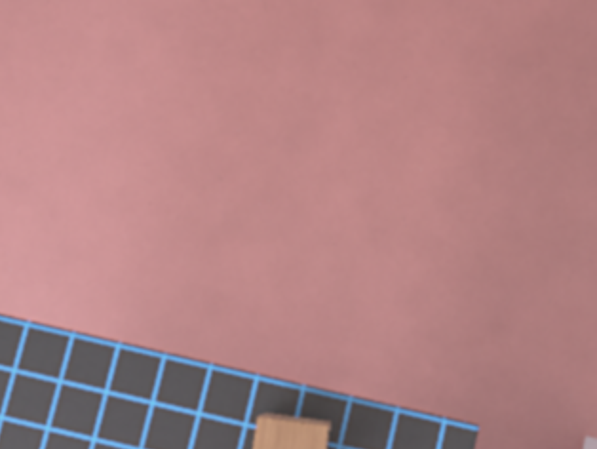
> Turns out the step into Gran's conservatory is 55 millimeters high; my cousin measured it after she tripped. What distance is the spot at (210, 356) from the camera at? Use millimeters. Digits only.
1226
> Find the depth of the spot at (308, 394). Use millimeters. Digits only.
489
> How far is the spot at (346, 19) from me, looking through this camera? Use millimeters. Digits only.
1351
